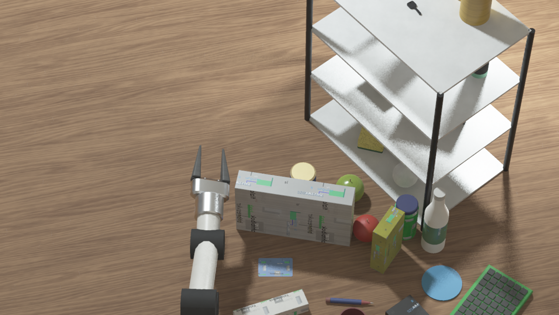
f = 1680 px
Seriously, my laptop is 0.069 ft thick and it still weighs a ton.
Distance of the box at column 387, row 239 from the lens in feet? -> Approximately 13.4 ft
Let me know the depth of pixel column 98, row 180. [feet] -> Approximately 14.4 ft
